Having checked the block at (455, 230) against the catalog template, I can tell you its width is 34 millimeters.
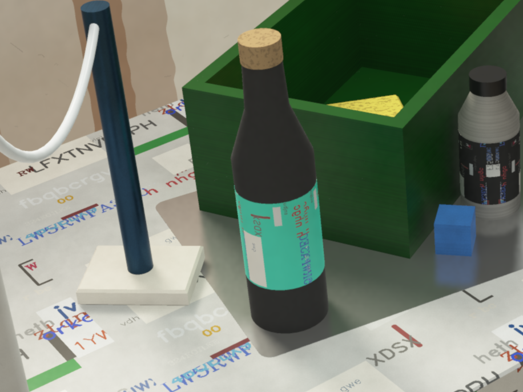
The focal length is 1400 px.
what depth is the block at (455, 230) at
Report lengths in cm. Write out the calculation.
Actual span ≈ 3.4 cm (from the question)
Edge pixels: (434, 229), (476, 231)
Apparent span = √((476 − 434)² + (231 − 229)²) = 42 px
Depth = focal length × actual span / apparent span = 1400 × 3.4 / 42 = 113.3 cm
